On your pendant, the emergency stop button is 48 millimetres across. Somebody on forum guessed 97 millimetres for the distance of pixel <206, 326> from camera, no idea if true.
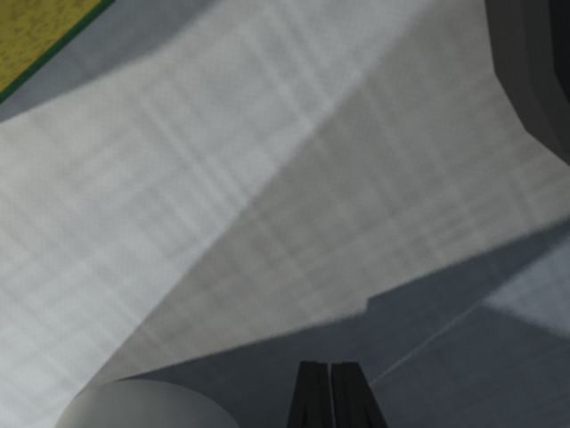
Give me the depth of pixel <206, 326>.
110 millimetres
